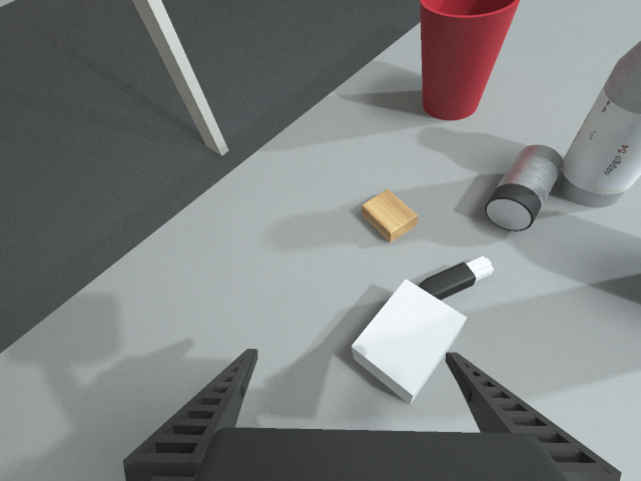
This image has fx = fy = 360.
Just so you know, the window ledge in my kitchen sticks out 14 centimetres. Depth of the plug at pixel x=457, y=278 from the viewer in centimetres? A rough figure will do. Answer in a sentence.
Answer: The camera is 24 centimetres from the plug at pixel x=457, y=278.
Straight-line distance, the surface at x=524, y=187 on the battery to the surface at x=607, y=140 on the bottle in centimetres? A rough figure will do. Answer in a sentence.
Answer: That's roughly 5 centimetres.
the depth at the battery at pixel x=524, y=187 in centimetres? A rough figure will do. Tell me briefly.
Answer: About 25 centimetres from the camera.
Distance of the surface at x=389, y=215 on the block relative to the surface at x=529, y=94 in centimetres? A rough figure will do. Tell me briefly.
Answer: roughly 21 centimetres
